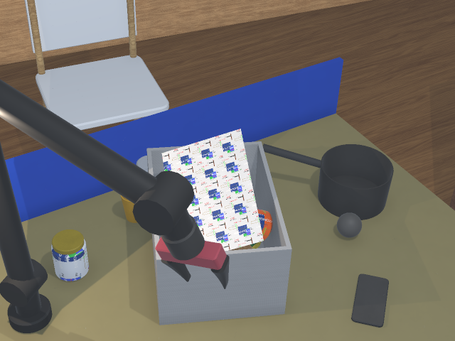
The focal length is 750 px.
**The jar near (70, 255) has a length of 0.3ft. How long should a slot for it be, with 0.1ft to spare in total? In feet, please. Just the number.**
0.4

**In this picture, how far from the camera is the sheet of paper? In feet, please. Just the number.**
4.2

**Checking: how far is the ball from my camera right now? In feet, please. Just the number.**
4.6

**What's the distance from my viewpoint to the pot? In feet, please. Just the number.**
5.2

